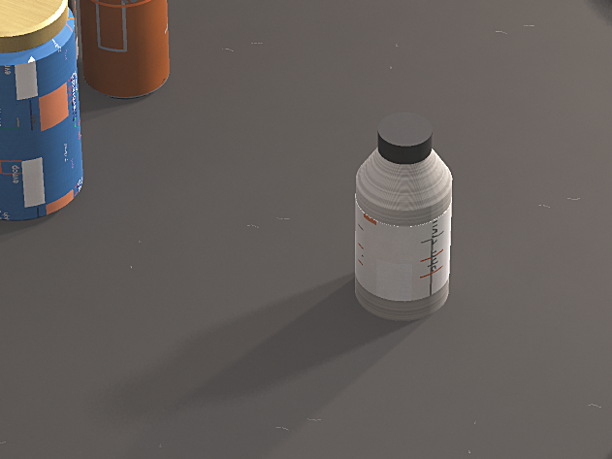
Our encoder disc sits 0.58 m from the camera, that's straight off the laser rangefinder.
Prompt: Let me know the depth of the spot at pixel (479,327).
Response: The camera is separated from the spot at pixel (479,327) by 1.87 m.

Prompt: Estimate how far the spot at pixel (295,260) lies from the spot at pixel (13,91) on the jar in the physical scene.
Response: The distance from the spot at pixel (13,91) on the jar to the spot at pixel (295,260) is 0.19 m.

